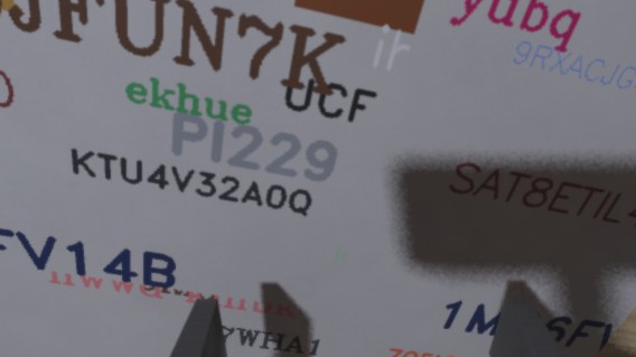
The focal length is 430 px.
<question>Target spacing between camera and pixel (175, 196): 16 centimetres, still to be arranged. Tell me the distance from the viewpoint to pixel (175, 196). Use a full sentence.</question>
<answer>The camera sees pixel (175, 196) at a depth of 12 centimetres.</answer>
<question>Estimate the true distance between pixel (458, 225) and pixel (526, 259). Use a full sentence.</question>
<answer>The segment joining pixel (458, 225) and pixel (526, 259) has a length of 3 centimetres.</answer>
